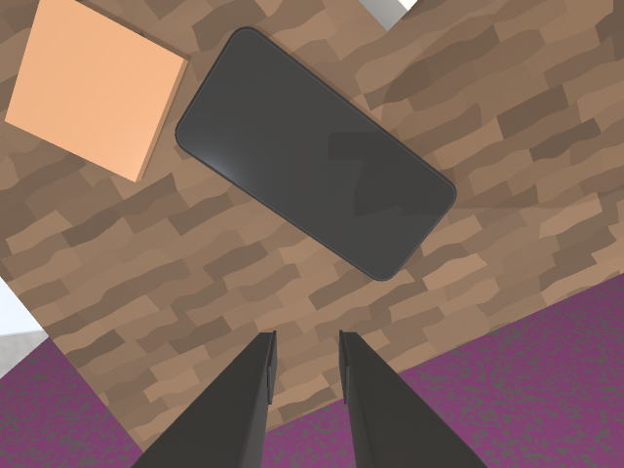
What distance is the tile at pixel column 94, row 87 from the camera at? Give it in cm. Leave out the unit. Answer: 18.2
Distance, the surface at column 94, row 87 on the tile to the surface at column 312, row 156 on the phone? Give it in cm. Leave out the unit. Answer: 10.9
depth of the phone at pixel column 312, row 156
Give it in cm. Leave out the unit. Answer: 19.5
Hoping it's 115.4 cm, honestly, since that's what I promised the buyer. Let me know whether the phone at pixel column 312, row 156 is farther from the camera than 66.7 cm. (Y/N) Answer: N
